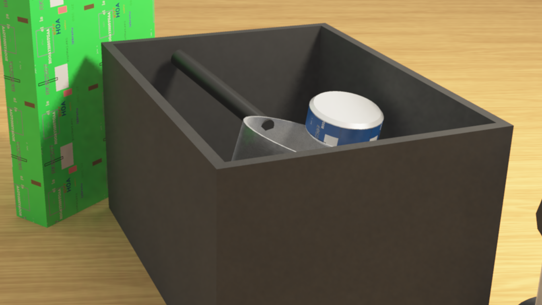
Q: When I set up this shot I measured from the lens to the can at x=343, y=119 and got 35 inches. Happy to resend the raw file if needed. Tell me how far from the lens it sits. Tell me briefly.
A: It's 35 inches.
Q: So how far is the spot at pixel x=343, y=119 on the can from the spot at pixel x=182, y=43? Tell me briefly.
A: It comes to 8.7 inches.
